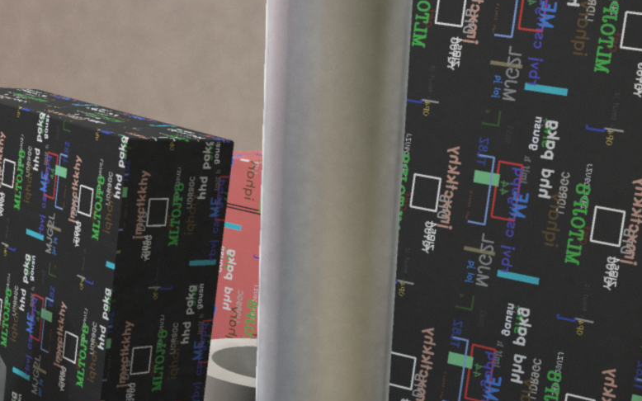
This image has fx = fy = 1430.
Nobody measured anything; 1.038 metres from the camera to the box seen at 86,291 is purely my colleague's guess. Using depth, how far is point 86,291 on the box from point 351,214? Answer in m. 0.207 metres
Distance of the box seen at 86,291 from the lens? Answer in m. 0.606 metres
